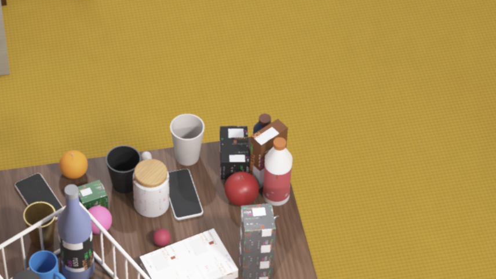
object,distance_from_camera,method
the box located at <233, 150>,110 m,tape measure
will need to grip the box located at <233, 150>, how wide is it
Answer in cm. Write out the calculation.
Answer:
110 m can't be right, so I'll go by the picture.
Distance ≈ 377.1 cm
Endpoints: (219, 152), (248, 152)
Span in pixels = 248 − 219 = 29 px
Focal length ≈ 1540 px
Real span = distance × span in pixels / focal length = 377.1 × 29 / 1540 = 7.1 cm
